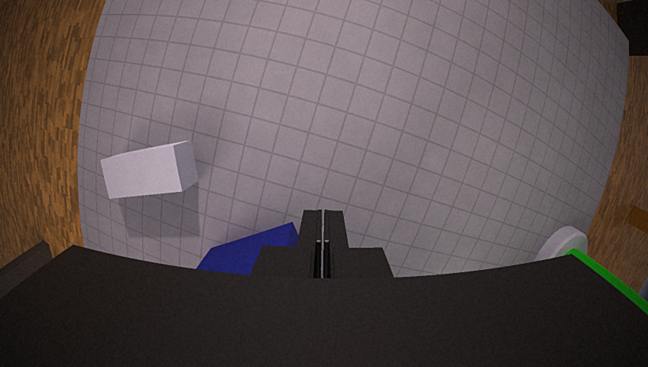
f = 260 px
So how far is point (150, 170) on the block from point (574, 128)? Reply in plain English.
The distance is about 36.8 cm.
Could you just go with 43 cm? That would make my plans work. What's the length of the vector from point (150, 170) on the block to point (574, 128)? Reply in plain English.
Approximately 36.8 cm.
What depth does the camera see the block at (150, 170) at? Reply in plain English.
I'd say 15.4 cm.
